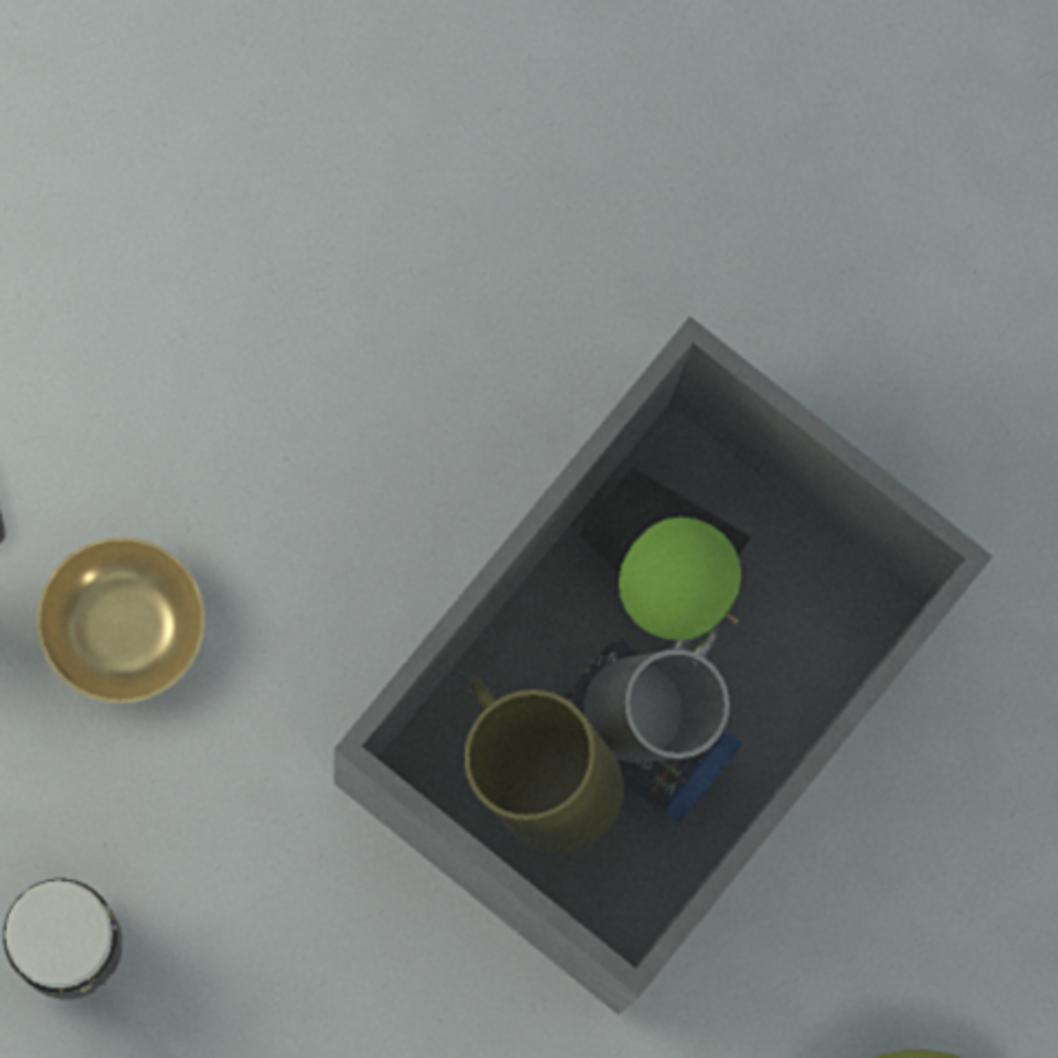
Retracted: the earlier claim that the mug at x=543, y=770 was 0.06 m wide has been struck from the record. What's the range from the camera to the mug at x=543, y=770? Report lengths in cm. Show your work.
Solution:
Real size ≈ 10.7 cm
Endpoints: (465, 764), (619, 769)
Size in the image = √((619 − 465)² + (769 − 764)²) = 154 px
Focal length ≈ 4480 px
Depth = focal length × real size / size in the image = 4480 × 10.7 / 154 = 311.3 cm
